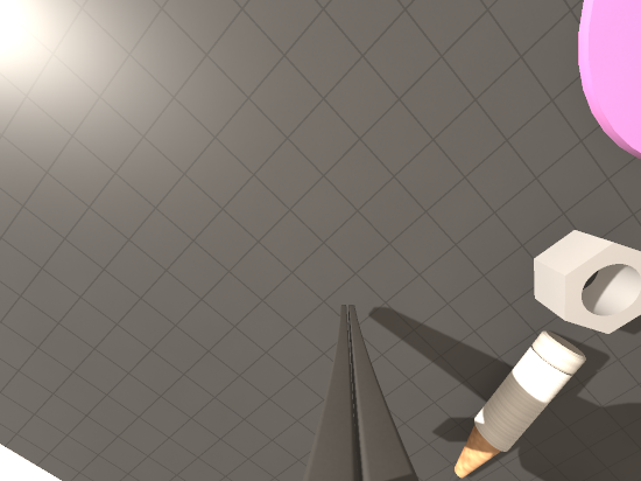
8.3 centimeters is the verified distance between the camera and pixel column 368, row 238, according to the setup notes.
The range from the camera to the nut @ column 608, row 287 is 7.7 centimeters.
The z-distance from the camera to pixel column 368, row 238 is 8.3 centimeters.
